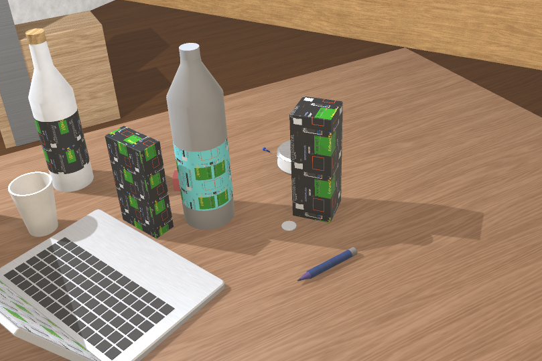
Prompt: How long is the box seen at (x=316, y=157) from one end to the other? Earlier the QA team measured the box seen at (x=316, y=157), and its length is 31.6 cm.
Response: 31.6 cm end to end.

